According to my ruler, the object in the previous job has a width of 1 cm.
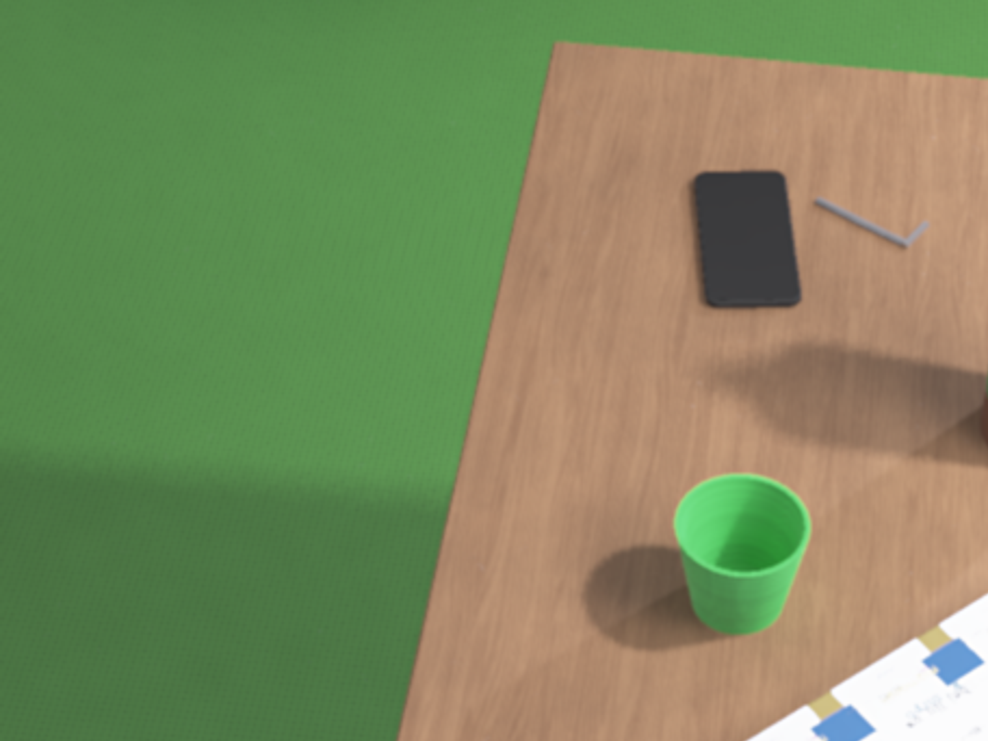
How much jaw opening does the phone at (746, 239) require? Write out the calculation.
Distance ~ 187.2 cm
Opposite edges: (701, 243), (792, 235)
Apparent size = sqrt((792 - 701)**2 + (243 - 235)**2) = 91 px
Focal length ~ 2480 px
Real size = distance * apparent size / focal length = 187.2 * 91 / 2480 = 6.9 cm
